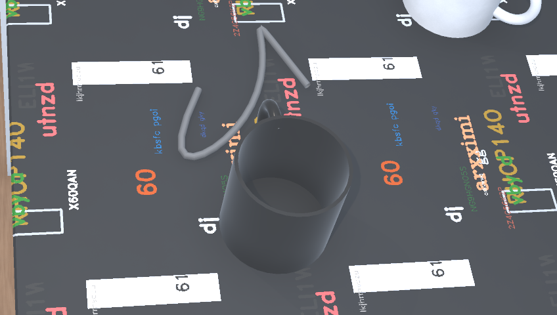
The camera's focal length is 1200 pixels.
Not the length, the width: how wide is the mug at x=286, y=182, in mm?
About 90 millimeters.
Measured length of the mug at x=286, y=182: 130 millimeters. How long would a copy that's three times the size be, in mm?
That comes to 390 millimeters.
